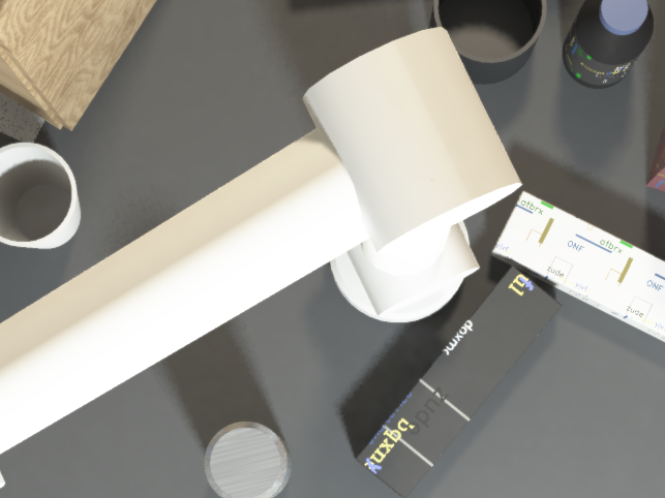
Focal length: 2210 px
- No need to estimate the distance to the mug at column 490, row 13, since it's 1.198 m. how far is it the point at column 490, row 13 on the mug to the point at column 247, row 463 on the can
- Between the point at column 490, row 13 on the mug and the point at column 247, row 463 on the can, the distance is 0.292 m.
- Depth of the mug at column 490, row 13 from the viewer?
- The distance from the camera to the mug at column 490, row 13 is 1.198 m.
